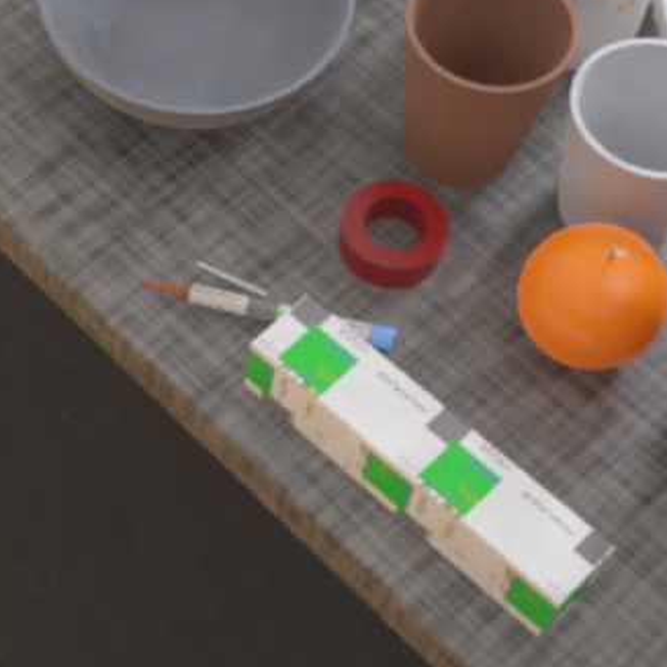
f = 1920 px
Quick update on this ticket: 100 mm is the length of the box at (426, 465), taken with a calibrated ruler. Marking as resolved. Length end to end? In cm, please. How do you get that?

Real span ≈ 10.0 cm (your figure)
No estimate is needed, so the answer is 10.0 cm.
